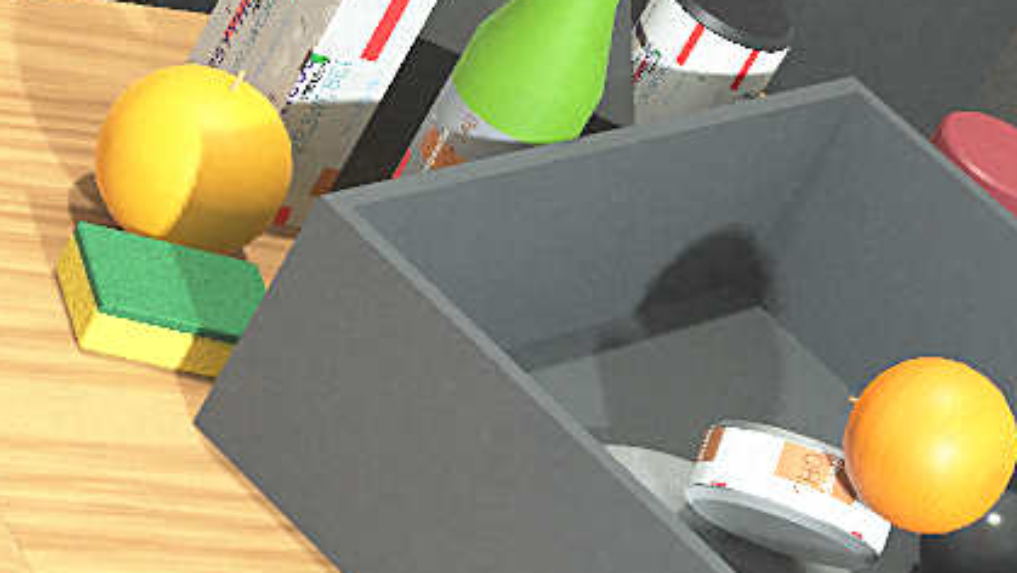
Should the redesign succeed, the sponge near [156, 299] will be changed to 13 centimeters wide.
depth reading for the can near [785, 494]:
184 centimeters
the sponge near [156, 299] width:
8 centimeters
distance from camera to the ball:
193 centimeters
